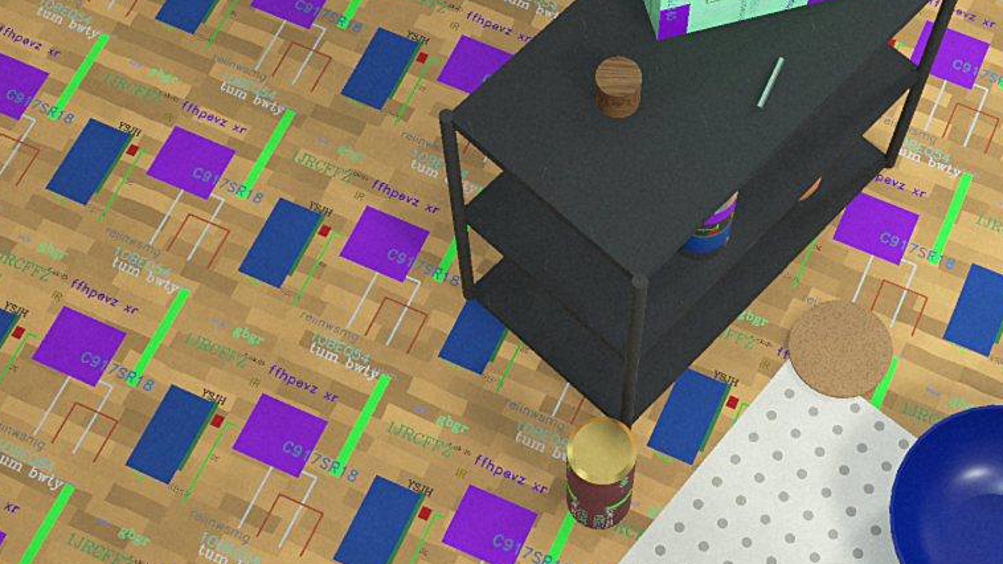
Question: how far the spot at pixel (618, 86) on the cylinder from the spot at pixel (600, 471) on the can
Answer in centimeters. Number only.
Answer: 29.4

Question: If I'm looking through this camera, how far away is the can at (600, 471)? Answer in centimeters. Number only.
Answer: 126.6

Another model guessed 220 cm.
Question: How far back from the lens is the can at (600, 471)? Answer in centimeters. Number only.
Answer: 126.6

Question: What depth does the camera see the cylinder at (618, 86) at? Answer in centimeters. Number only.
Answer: 115.6

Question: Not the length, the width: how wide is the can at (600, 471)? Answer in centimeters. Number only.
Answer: 5

